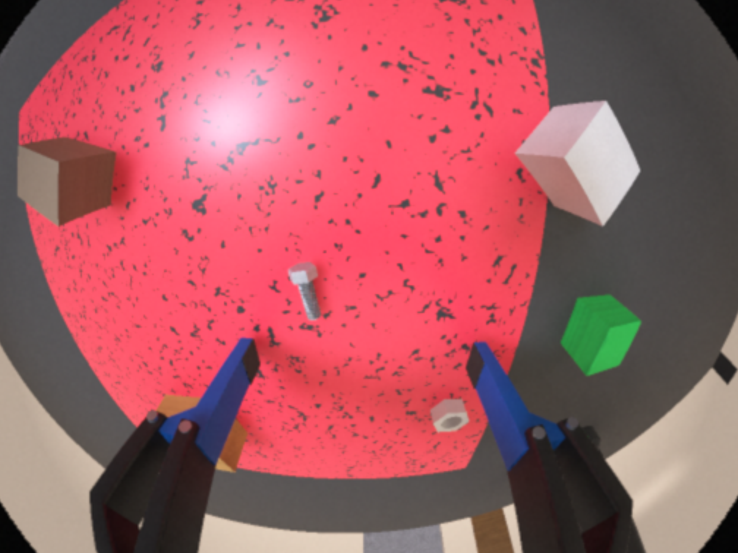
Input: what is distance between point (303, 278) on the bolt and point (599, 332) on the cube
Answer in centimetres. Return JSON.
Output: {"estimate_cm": 13.2}
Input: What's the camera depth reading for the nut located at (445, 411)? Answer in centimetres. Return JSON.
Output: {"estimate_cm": 12.7}
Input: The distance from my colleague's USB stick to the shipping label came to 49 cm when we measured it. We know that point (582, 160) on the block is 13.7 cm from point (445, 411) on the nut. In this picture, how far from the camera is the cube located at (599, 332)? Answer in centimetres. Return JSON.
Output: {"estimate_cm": 9.4}
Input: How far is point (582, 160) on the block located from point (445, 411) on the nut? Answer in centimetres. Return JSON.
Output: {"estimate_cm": 13.7}
